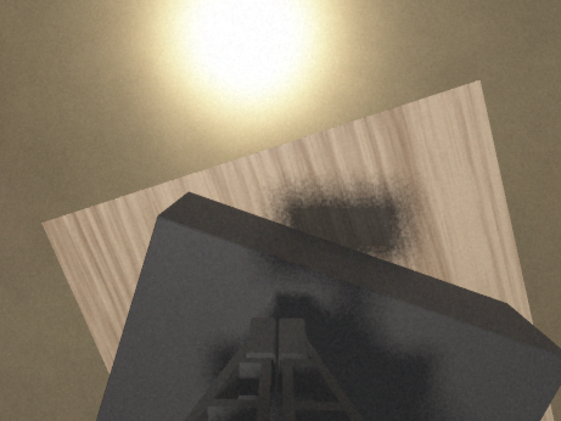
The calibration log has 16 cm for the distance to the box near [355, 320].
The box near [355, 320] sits 16 cm from the camera.
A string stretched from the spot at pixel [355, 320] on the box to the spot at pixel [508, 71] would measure 12.9 cm.
